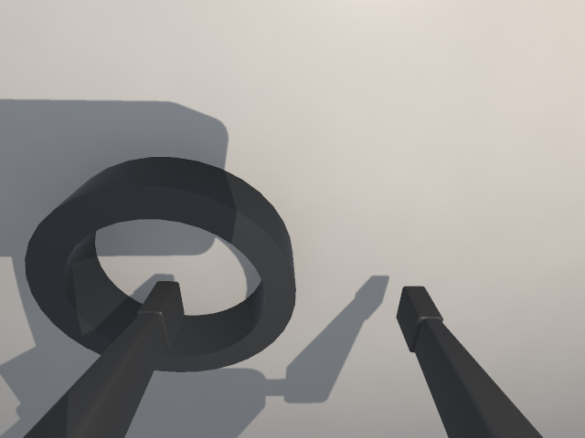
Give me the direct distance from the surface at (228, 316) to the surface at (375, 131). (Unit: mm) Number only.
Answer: 112
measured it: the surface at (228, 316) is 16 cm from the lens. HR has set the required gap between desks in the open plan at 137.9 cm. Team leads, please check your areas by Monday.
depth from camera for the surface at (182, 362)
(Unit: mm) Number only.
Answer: 148
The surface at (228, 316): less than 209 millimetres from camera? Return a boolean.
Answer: true
